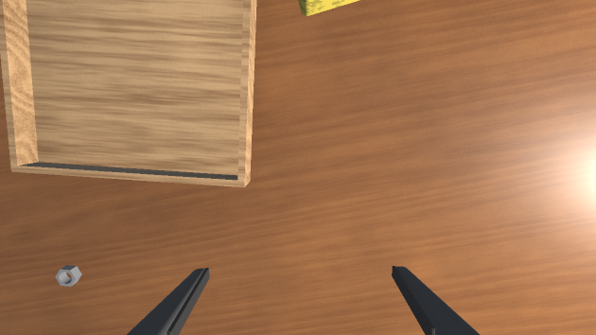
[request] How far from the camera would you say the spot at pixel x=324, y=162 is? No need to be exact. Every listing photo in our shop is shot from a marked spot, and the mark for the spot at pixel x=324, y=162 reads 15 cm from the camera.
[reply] 15 cm.
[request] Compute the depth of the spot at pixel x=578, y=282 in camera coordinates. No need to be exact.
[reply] 16 cm.
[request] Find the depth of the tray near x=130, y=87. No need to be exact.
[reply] 14 cm.
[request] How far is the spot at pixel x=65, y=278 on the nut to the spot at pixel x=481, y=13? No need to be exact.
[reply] 24 cm.
